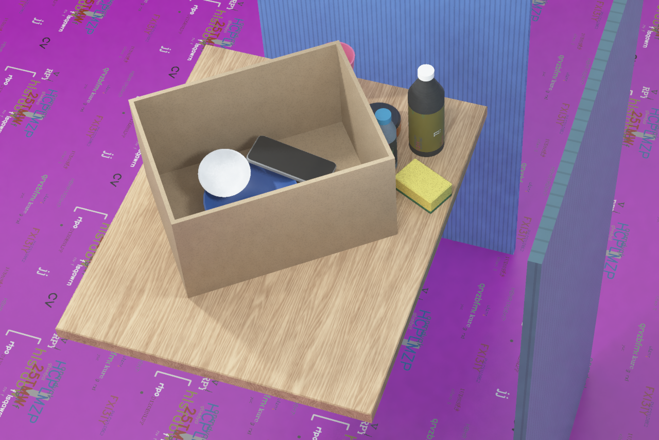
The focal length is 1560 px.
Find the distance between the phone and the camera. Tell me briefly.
2.9 meters or so.
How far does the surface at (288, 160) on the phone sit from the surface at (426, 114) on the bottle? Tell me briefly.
Estimated: 0.27 meters.
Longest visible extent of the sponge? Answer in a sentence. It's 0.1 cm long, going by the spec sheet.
0.1 cm can't be right. It looks like about 0.1 meters.
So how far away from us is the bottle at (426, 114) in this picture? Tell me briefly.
About 2.86 meters from the camera.
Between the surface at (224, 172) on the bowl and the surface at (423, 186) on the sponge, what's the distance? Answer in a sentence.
It's about 0.37 meters.
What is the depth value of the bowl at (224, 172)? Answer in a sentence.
That's 2.89 meters.
